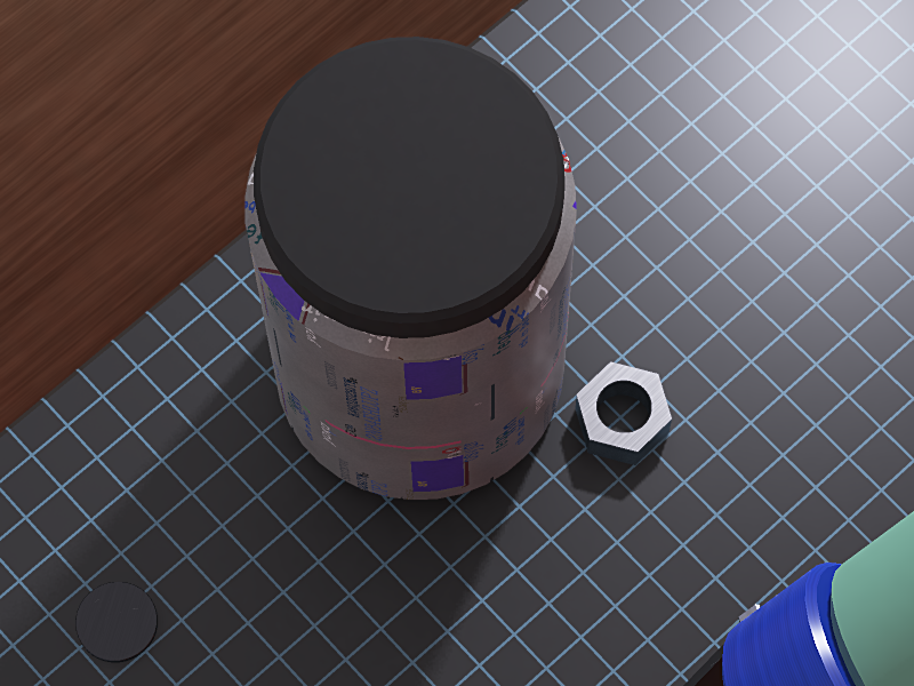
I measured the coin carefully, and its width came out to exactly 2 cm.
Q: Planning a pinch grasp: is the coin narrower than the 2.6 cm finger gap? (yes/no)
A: yes
